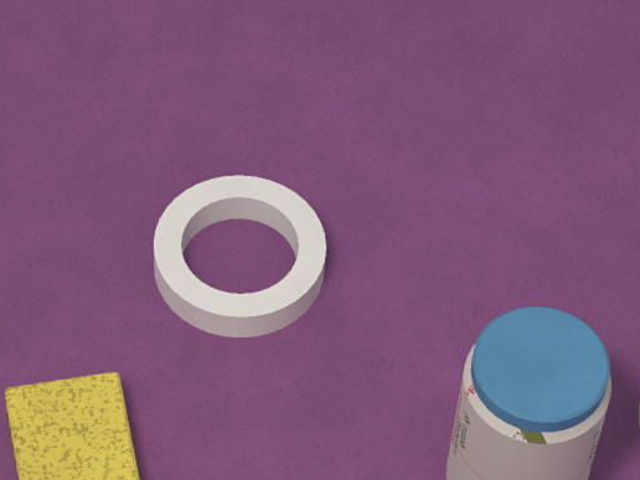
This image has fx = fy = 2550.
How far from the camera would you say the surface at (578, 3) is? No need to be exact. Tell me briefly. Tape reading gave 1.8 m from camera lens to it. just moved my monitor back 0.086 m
The depth of the surface at (578, 3) is 1.8 m.
